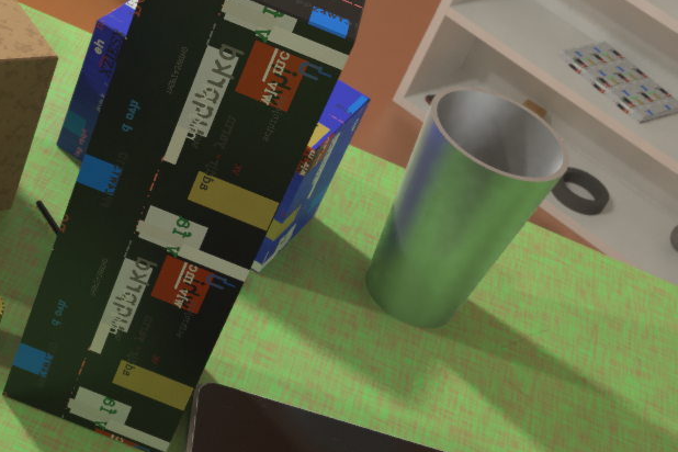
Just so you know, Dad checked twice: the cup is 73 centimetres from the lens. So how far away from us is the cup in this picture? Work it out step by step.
Depth = 73.0 cm (your figure)
So the depth is 73.0 cm.
